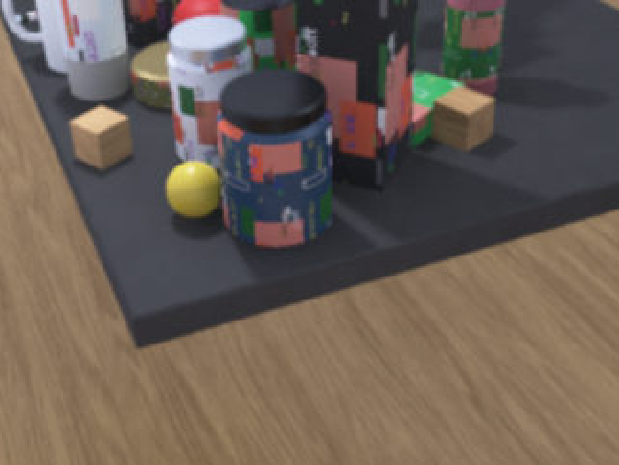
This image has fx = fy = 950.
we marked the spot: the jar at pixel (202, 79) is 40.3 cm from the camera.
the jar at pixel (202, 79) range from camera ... 40.3 cm
